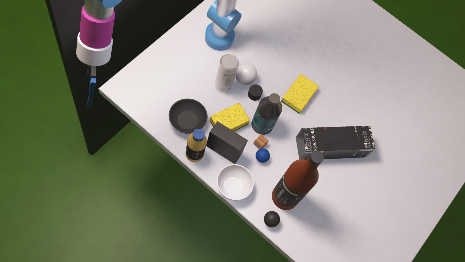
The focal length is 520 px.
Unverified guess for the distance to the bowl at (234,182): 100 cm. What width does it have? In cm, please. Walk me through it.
Depth: about 139.4 cm
Endpoints: (216, 182), (253, 182)
Apparent span = 253 - 216 = 37 px
Physical span = depth * apparent span / focal length = 139.4 * 37 / 520 = 9.9 cm
